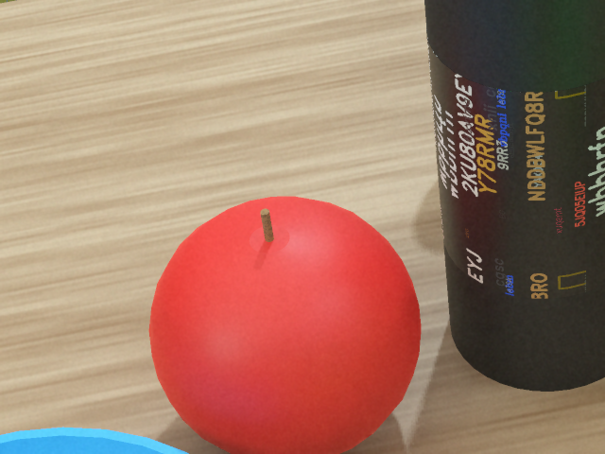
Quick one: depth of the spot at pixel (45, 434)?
roughly 47 centimetres
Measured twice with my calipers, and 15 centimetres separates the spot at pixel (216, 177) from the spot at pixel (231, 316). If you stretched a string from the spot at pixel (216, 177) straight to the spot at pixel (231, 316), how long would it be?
15 centimetres
